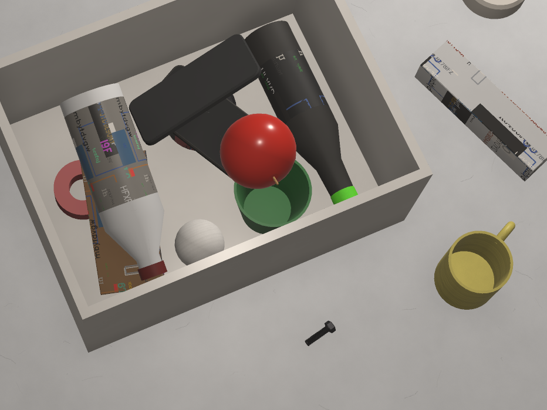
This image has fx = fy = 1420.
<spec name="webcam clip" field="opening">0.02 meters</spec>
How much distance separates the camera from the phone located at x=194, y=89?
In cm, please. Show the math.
True size: about 15.0 cm
Opposite edges: (136, 126), (251, 52)
Apparent size = sqrt((251 - 136)^2 + (126 - 52)^2) = 137 px
Depth = focal length * true size / apparent size = 1420 * 15.0 / 137 = 155.5 cm
